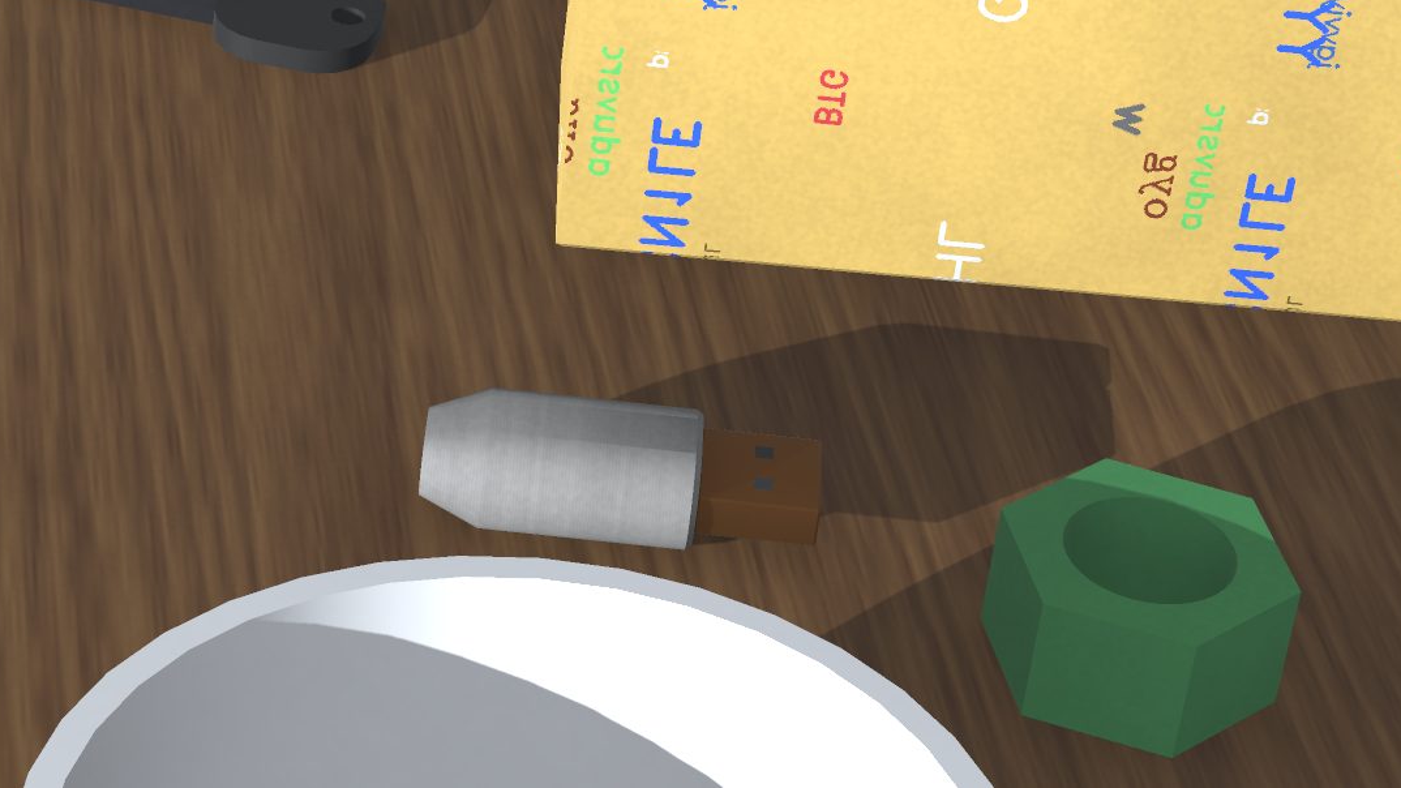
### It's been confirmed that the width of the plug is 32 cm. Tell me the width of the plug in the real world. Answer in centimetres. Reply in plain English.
I think there's been a mix-up: it looks like 1.4 cm, not 32 cm.

